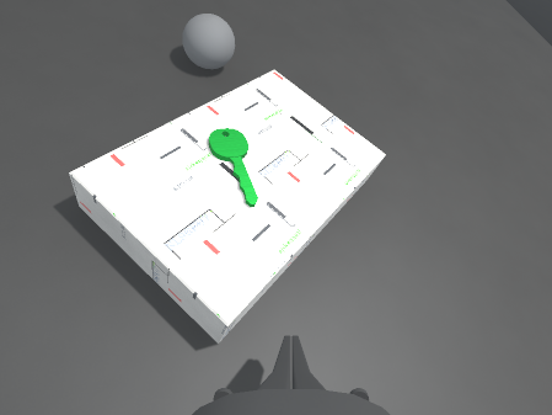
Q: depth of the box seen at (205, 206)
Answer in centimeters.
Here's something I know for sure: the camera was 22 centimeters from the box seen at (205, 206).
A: 22 centimeters
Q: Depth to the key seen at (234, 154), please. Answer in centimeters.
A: 24.3 centimeters
